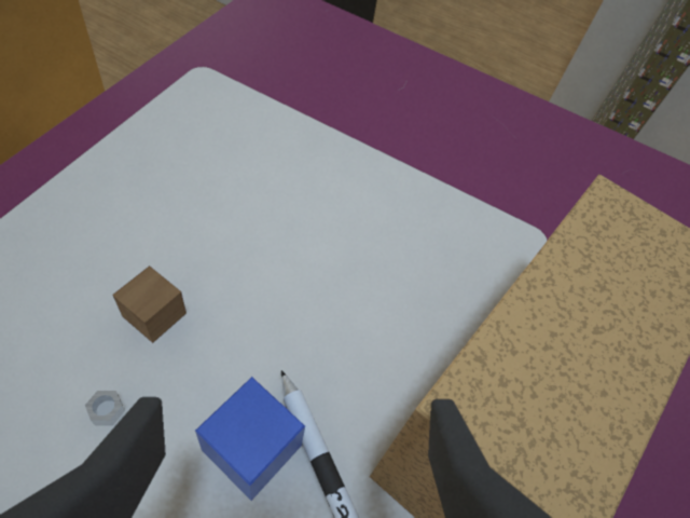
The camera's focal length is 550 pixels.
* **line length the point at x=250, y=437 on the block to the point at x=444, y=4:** 216 cm.
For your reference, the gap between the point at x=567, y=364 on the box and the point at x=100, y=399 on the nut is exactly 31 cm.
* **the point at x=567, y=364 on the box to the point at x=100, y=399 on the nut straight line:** 31 cm.
